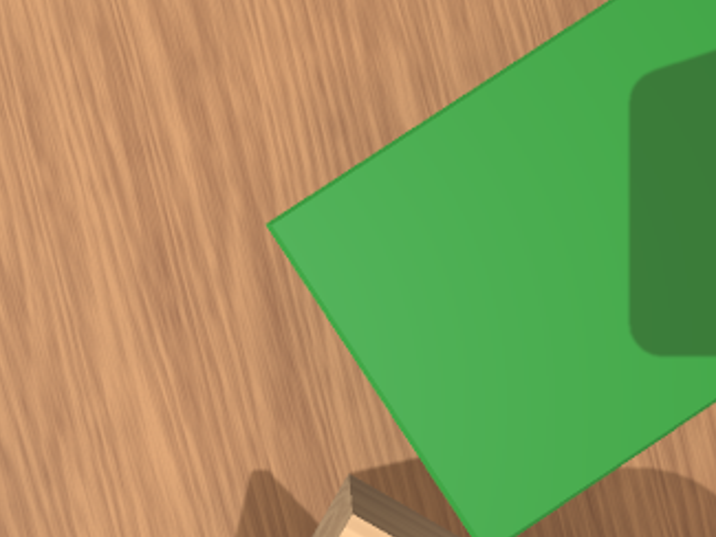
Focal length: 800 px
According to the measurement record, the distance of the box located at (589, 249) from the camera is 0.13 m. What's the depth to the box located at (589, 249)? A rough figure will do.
0.13 m

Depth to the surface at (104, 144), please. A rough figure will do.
Roughly 0.2 m

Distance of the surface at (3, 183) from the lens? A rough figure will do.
Roughly 0.2 m

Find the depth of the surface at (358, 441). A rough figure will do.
Roughly 0.2 m

